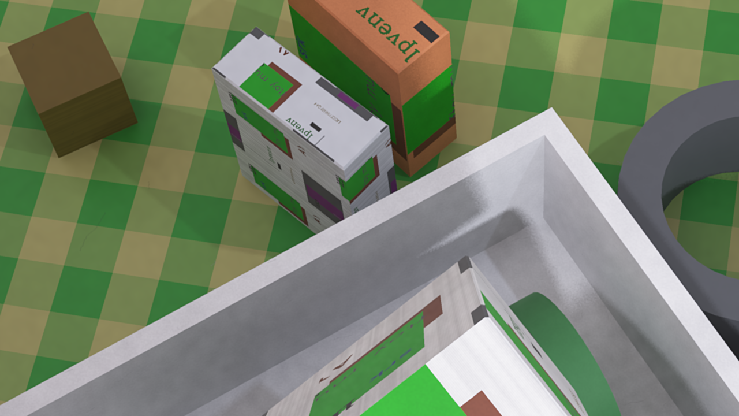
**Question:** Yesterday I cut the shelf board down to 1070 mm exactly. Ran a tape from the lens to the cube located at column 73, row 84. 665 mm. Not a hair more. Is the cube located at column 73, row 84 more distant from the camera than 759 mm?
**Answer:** no

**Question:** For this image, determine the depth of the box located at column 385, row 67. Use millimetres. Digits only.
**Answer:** 615

